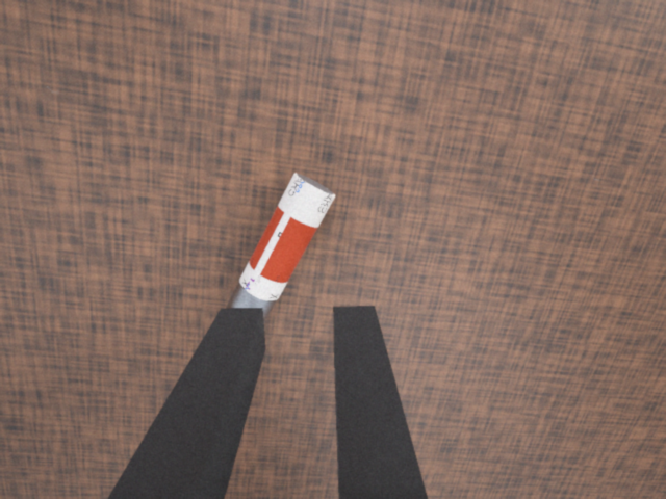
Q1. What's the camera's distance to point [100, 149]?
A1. Around 141 mm.

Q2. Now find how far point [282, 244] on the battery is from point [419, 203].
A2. It comes to 63 mm.

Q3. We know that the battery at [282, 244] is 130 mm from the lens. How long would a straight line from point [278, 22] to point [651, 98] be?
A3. 144 mm

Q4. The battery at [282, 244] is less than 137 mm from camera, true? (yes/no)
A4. Yes.

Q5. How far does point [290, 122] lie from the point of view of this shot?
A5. That's 133 mm.

